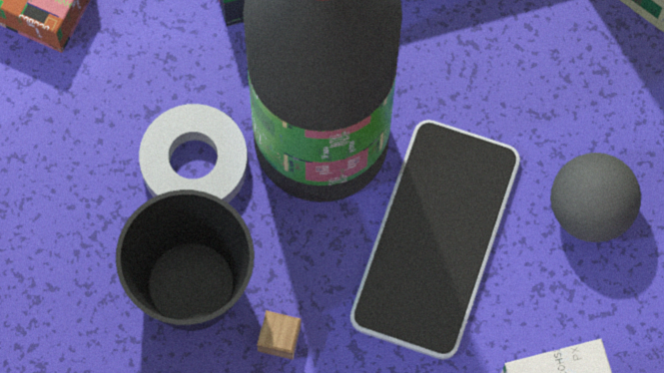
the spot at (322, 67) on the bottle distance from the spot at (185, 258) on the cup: 0.26 m
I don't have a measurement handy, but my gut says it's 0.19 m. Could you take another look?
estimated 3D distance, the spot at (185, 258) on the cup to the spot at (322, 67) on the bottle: 0.26 m
